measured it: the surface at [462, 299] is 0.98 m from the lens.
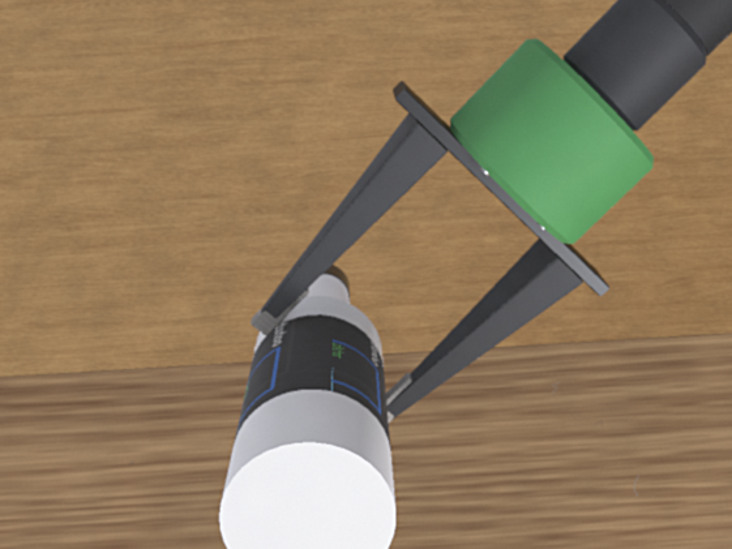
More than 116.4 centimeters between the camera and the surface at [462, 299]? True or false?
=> False
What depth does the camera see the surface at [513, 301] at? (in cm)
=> The camera is 30.8 centimeters from the surface at [513, 301].
